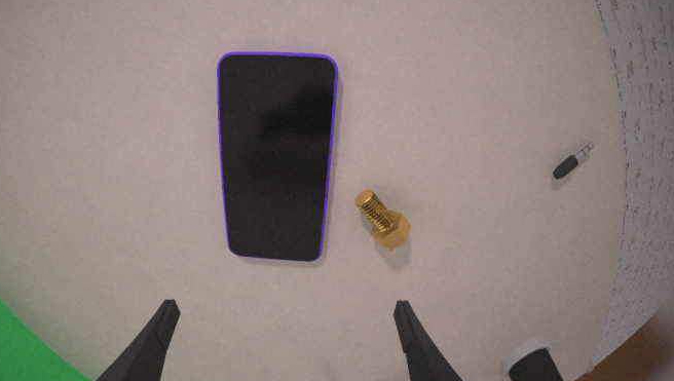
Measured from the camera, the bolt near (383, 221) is 0.21 m away.
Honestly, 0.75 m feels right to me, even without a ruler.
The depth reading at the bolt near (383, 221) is 0.21 m.
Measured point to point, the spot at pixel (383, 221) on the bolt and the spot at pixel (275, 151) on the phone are 0.09 m apart.
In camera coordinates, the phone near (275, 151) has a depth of 0.19 m.
